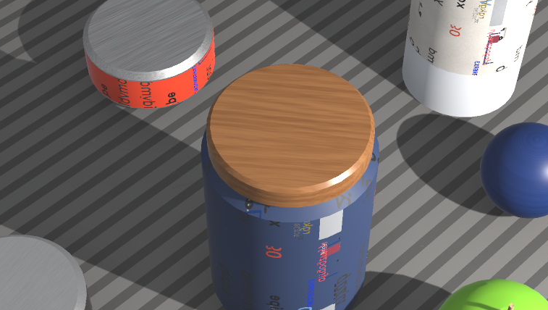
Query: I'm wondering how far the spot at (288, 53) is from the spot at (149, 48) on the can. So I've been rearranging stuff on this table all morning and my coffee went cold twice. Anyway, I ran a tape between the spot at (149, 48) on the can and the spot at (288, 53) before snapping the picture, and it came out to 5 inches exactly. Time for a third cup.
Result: 5 inches
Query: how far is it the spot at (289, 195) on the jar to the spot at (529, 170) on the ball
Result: around 8.9 inches
